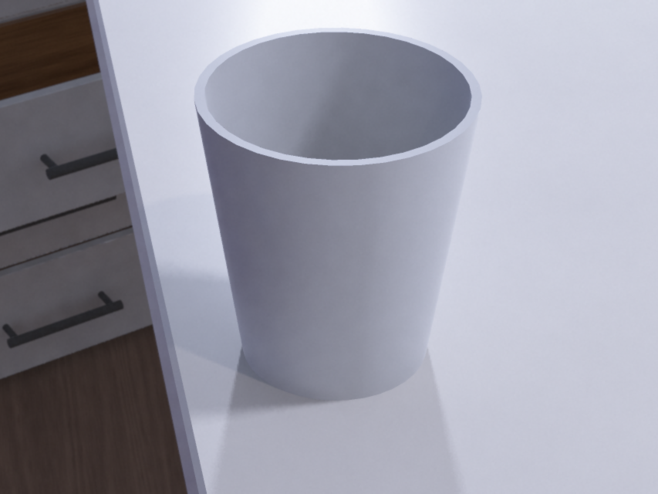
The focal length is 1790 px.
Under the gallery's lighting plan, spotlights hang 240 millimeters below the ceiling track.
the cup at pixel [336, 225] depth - 499 millimeters
